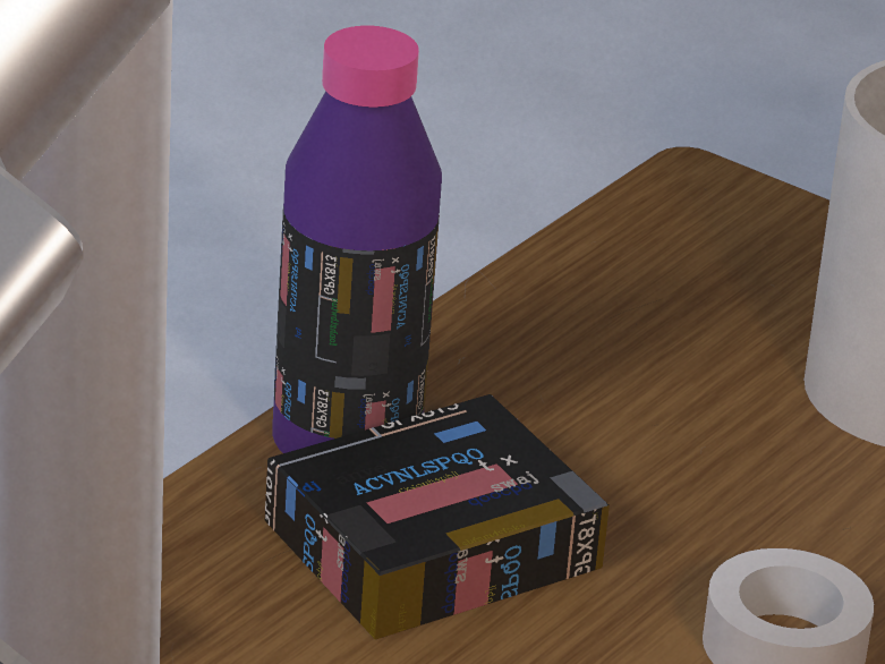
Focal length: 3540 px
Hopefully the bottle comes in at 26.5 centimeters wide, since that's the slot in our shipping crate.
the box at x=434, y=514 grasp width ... 9.2 centimeters.
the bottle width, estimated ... 5 centimeters.
